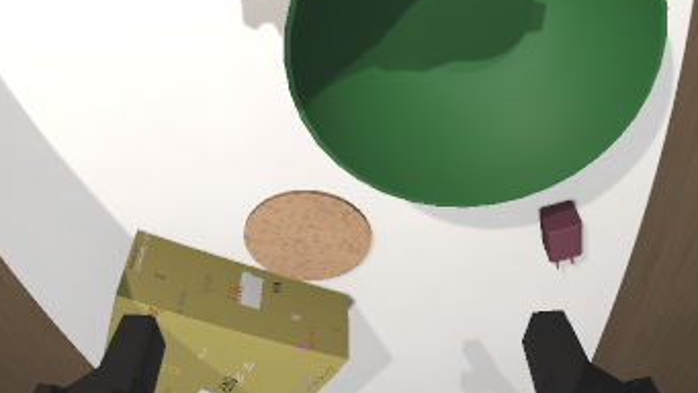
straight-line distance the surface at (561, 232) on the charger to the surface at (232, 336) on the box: 25 cm
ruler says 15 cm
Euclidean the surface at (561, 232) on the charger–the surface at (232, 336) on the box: 15 cm
